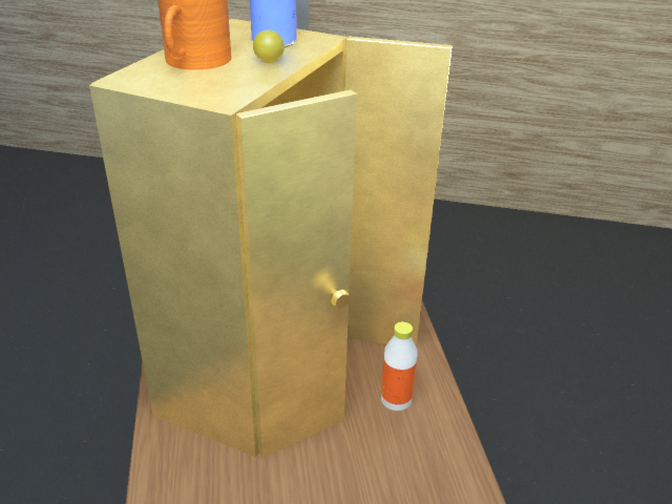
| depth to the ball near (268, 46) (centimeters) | 89.6 |
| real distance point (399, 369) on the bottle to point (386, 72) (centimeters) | 48.6 |
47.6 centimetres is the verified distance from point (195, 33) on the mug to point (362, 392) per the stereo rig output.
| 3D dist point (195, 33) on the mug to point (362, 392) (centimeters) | 47.6 |
